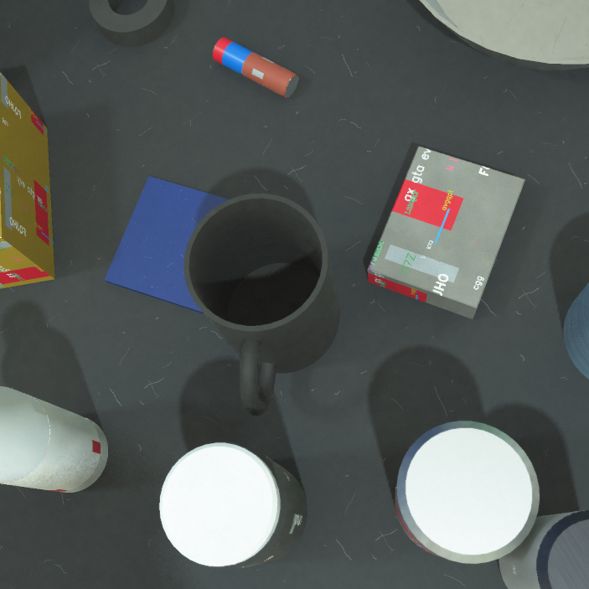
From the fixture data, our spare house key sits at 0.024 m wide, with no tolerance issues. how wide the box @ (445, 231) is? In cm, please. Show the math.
Depth: about 51.0 cm
Opposite edges: (392, 210), (499, 250)
Span in pixels = sqrt((499 - 392)^2 + (250 - 210)^2) = 114 px
Focal length: about 800 px
Actual span = depth * span in pixels / focal length = 51.0 * 114 / 800 = 7.3 cm
